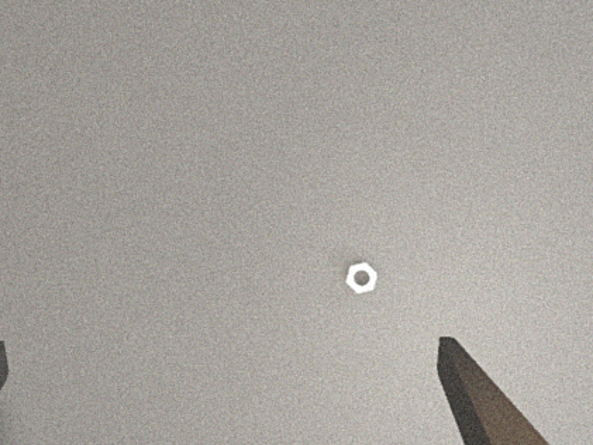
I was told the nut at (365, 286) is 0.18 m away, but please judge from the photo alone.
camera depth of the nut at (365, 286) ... 0.41 m
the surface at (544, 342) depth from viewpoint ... 0.408 m
